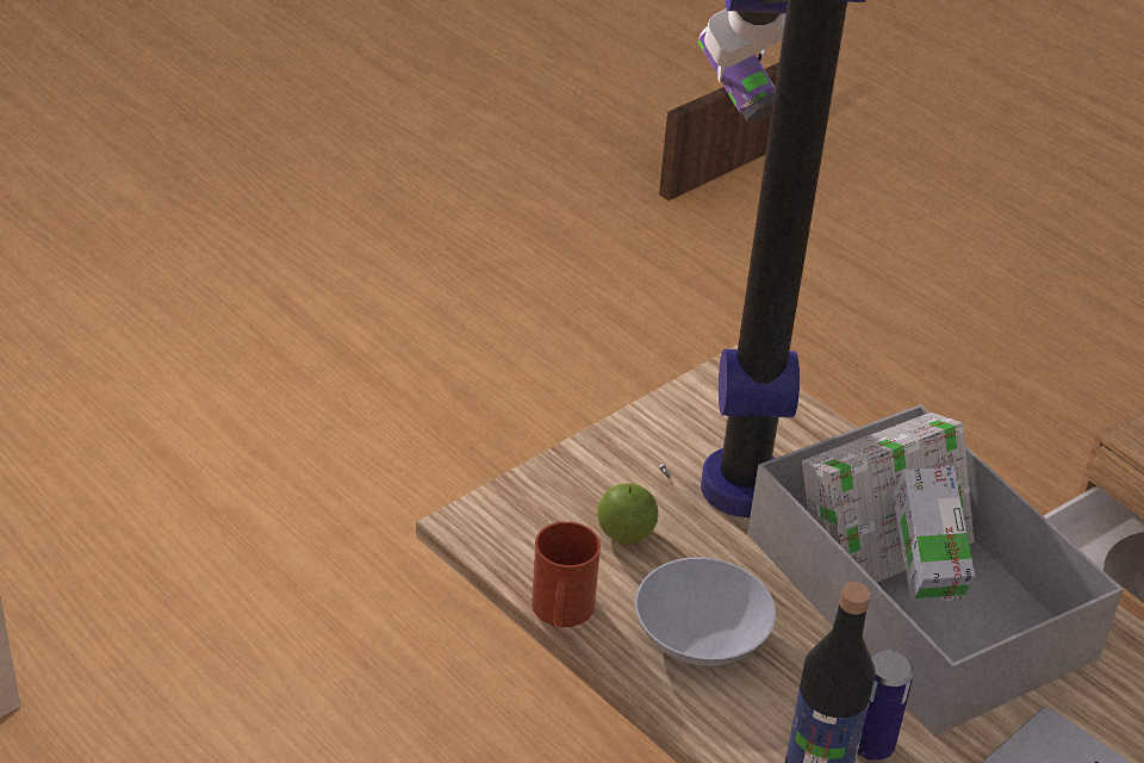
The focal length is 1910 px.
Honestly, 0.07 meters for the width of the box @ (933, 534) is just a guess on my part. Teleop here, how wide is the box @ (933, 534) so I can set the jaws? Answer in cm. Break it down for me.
Depth: about 226.1 cm
Opposite edges: (901, 540), (966, 528)
Span in pixels = sqrt((966 - 901)^2 + (540 - 528)^2) = 66 px
Actual span = depth * span in pixels / focal length = 226.1 * 66 / 1910 = 7.8 cm
